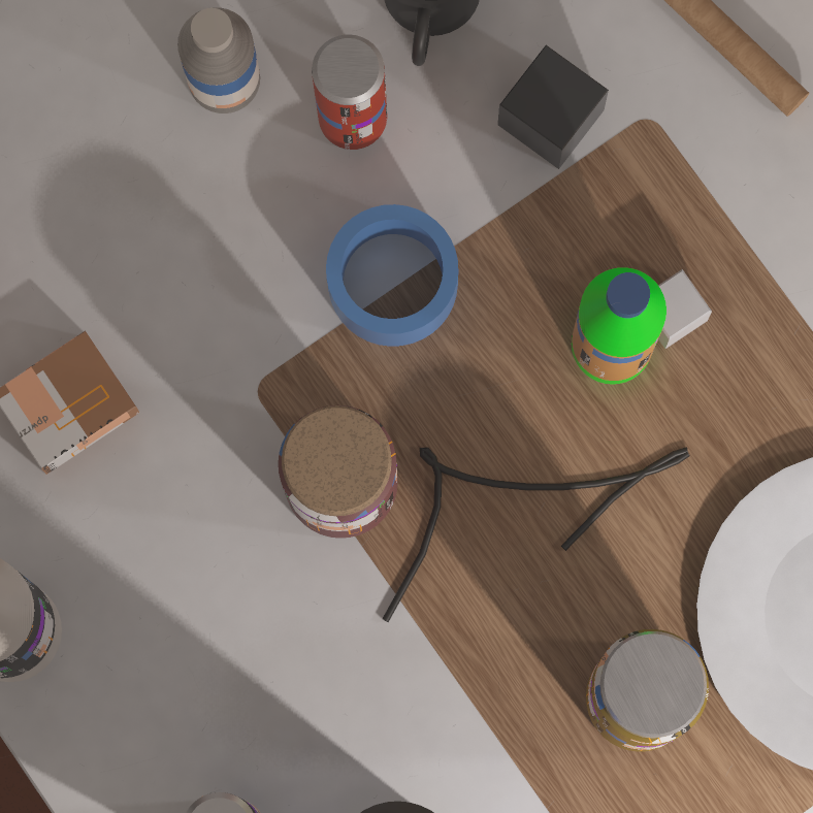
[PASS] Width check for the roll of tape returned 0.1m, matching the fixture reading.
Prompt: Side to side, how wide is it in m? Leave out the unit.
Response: 0.1

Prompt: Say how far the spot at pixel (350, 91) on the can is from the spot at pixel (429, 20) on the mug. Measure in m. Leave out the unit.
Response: 0.14

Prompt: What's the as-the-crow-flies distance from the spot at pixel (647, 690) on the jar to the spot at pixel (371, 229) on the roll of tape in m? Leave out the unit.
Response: 0.43

